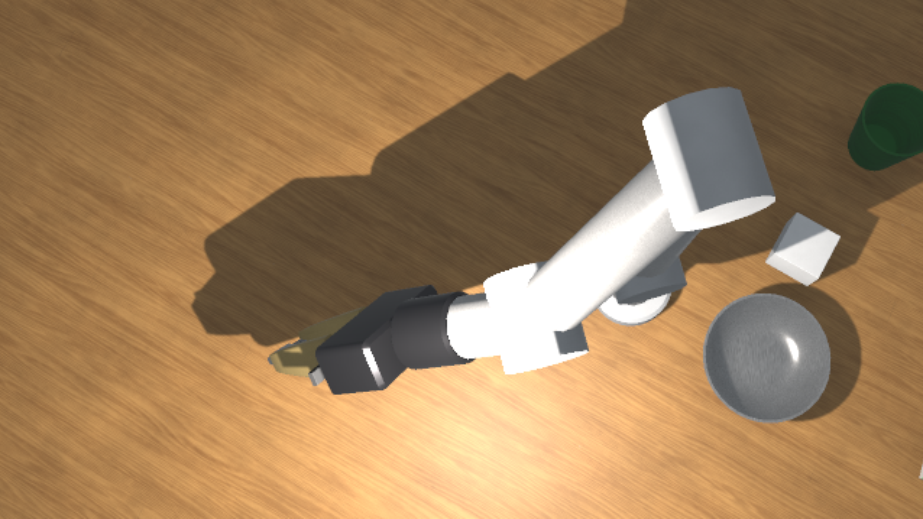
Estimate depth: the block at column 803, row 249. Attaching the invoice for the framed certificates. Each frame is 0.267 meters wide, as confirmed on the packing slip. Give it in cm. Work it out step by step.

Physical span ≈ 5.8 cm
Endpoints: (780, 236), (827, 263)
Span in the image = √((827 − 780)² + (263 − 236)²) = 54 px
Focal length ≈ 980 px
Distance from the camera = focal length × physical span / span in the image = 980 × 5.8 / 54 = 105.3 cm
